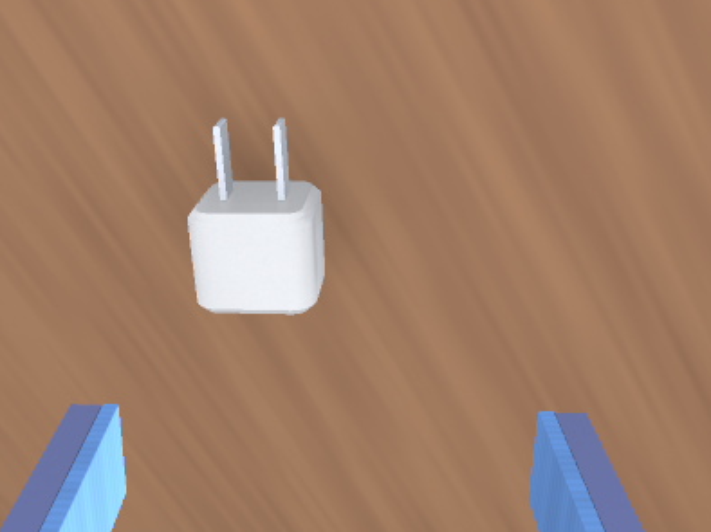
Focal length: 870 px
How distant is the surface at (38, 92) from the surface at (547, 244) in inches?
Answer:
4.8
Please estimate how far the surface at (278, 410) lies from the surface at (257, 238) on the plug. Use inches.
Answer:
2.5
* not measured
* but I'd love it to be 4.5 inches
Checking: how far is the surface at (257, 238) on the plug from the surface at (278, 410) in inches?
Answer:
2.5
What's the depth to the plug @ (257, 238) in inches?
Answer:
7.1
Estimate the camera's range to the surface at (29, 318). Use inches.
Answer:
8.8
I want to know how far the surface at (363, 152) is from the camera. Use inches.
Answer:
7.7
